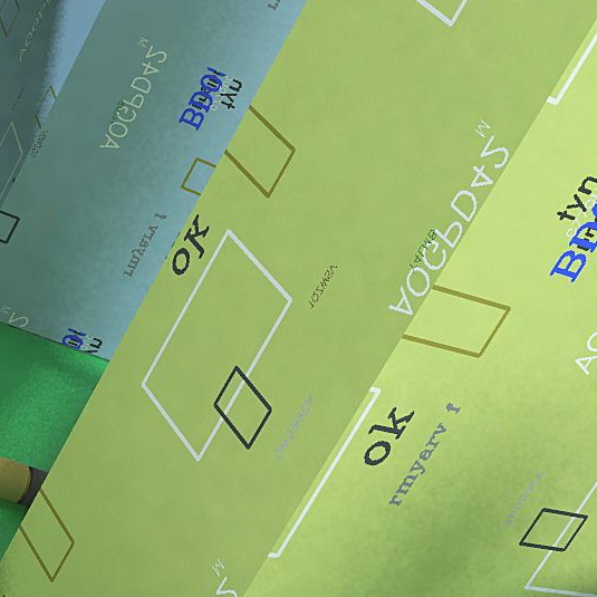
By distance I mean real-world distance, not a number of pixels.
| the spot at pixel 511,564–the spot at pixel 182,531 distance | 65 millimetres |
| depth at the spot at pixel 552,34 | 264 millimetres |
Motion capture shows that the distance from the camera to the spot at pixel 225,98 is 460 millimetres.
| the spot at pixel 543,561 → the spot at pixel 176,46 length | 185 millimetres |
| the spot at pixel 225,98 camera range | 460 millimetres |
